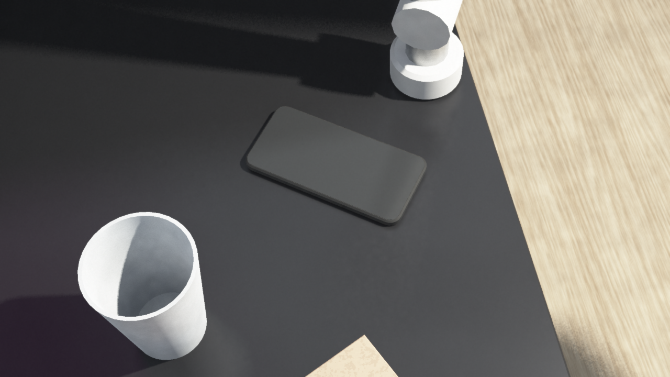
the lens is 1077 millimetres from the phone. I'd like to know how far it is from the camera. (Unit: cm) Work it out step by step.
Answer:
Depth = 107.7 cm (given)
Answer: 107.7 cm
